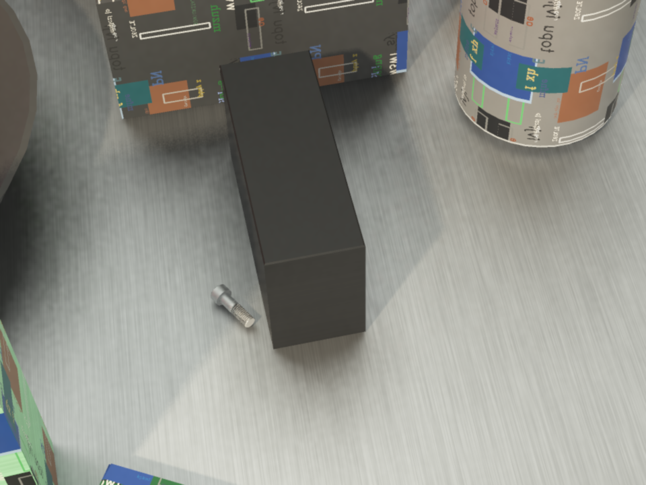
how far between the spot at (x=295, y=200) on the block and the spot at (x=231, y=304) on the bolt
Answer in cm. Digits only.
6

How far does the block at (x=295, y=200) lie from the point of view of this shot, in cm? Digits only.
47.2

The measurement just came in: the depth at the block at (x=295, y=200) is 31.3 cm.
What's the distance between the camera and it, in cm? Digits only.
31.3

